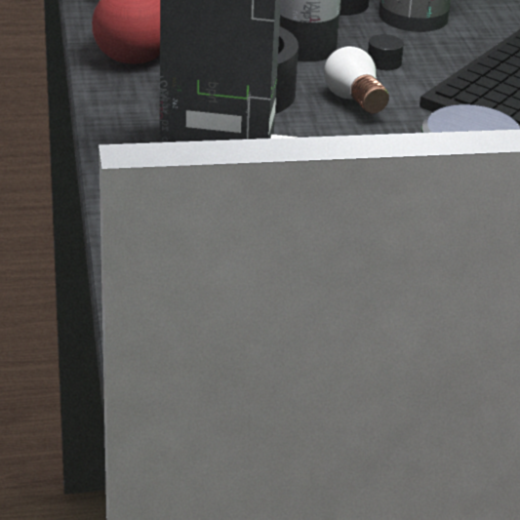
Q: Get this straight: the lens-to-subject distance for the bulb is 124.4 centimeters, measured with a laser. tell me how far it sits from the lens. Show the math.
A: Distance from the camera = 124.4 cm (your figure)
Answer: 124.4 cm
